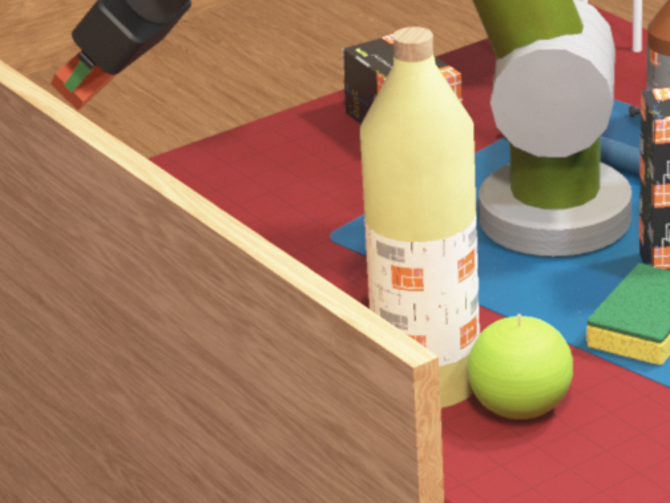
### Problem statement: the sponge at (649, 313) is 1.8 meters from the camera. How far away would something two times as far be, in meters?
3.6 meters.

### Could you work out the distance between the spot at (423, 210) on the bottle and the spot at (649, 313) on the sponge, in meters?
0.24 meters.

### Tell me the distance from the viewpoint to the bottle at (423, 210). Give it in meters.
1.66 meters.

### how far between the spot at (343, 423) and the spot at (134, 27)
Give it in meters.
0.53 meters.

